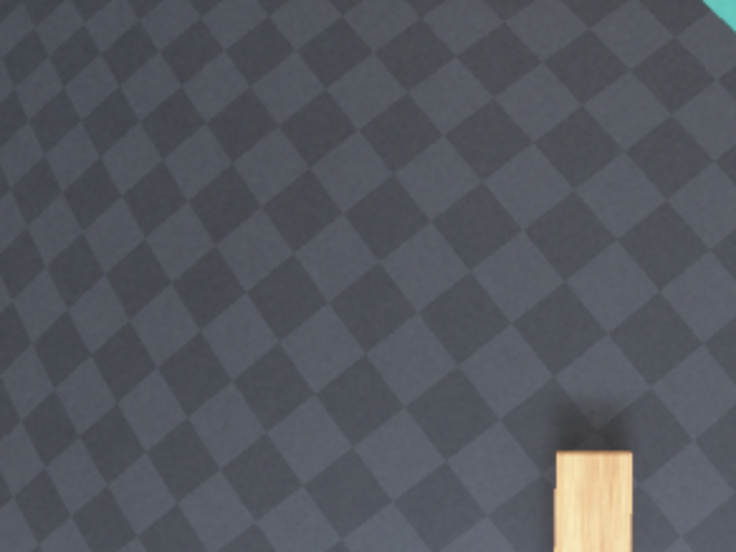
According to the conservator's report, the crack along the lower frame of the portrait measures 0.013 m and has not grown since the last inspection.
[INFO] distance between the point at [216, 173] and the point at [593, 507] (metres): 0.257
